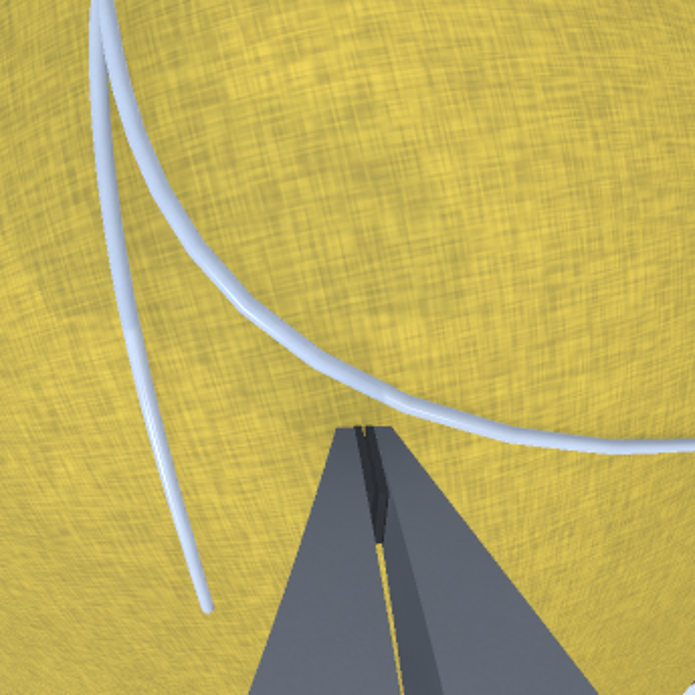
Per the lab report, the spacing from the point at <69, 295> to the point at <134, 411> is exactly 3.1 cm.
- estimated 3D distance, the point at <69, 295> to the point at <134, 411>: 3.1 cm
